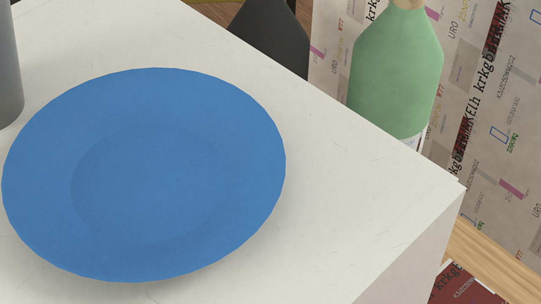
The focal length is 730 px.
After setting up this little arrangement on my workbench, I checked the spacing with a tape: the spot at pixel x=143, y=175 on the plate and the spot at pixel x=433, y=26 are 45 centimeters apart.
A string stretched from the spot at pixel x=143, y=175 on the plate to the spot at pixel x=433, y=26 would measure 45 centimeters.
